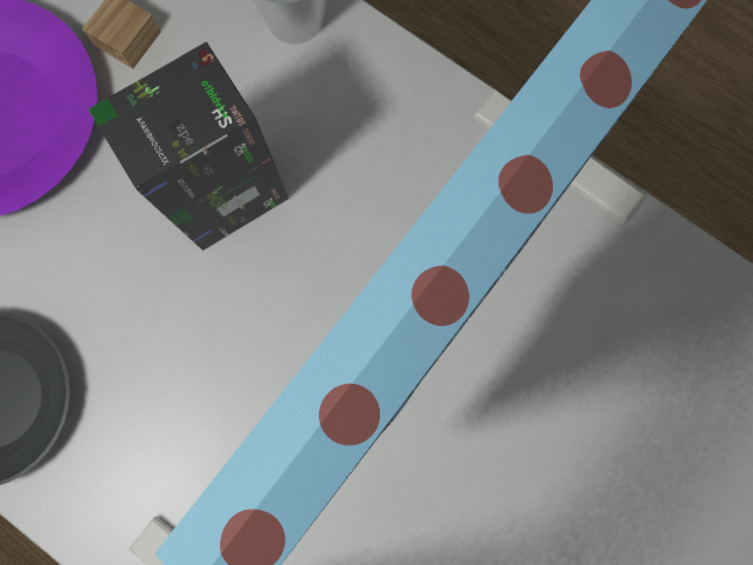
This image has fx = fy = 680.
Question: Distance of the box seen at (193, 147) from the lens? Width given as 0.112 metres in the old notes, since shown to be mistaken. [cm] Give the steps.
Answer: Actual span ≈ 8.6 cm
Edges: (134, 186), (253, 115)
Apparent span = √((253 - 134)² + (186 - 115)²) = 139 px
Depth = focal length · actual span / apparent span = 680 · 8.6 / 139 = 42.1 cm
